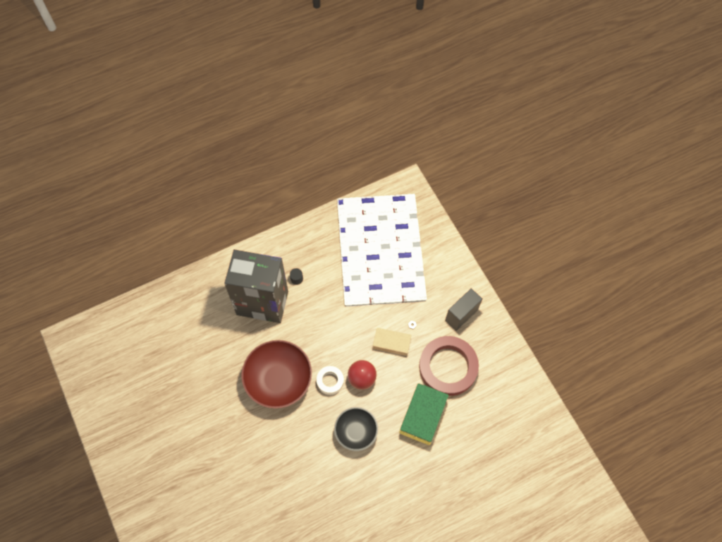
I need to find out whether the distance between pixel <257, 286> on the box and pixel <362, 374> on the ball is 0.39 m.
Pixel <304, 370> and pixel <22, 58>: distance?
Around 1.96 m

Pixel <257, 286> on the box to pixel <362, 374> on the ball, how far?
Around 0.26 m

